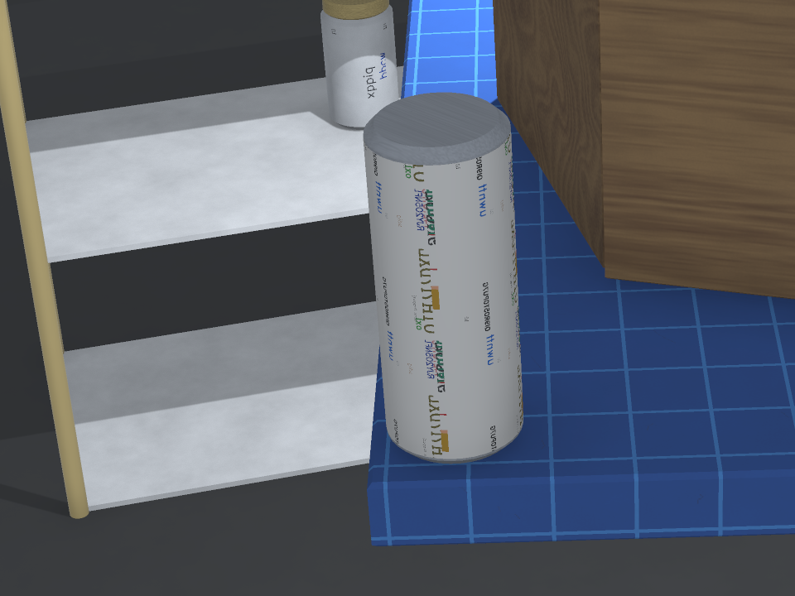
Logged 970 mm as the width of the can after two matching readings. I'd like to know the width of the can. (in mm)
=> Roughly 52 mm. The 970 mm figure must have the wrong number or unit.
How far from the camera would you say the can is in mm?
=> About 798 mm
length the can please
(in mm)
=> About 139 mm
